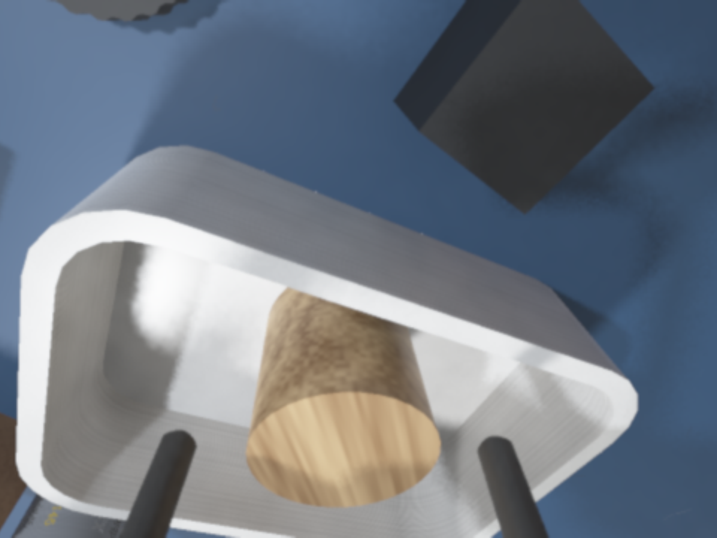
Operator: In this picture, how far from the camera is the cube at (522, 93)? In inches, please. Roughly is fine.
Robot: 4 inches
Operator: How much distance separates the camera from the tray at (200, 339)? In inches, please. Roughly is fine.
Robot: 7 inches
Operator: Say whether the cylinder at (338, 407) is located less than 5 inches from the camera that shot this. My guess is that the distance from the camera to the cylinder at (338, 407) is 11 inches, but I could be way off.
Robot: Yes
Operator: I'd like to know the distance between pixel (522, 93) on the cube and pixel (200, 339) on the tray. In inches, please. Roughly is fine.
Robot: 6 inches
